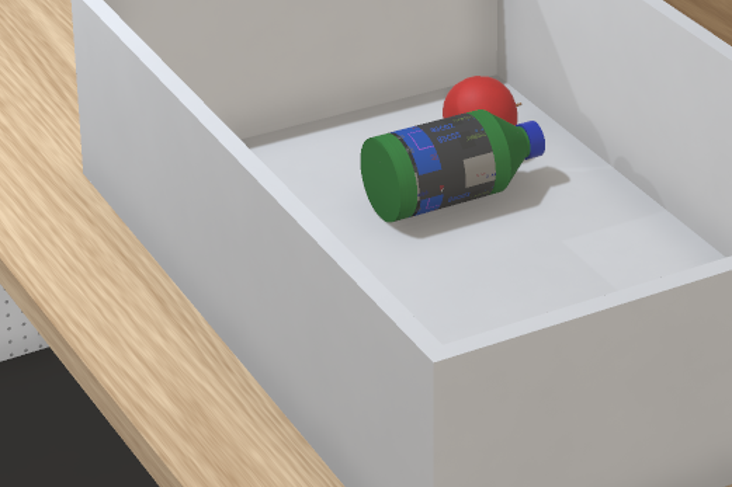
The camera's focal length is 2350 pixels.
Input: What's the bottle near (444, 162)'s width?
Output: About 0.2 feet
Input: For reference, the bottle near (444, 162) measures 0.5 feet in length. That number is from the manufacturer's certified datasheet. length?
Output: 0.5 feet
